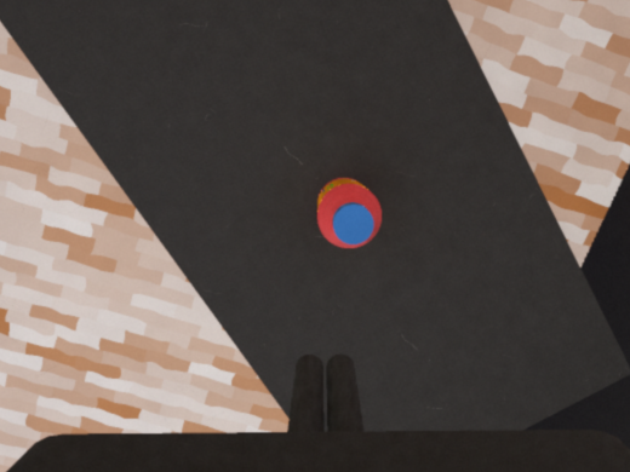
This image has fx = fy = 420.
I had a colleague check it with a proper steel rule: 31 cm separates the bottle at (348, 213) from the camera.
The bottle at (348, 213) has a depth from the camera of 31 cm.
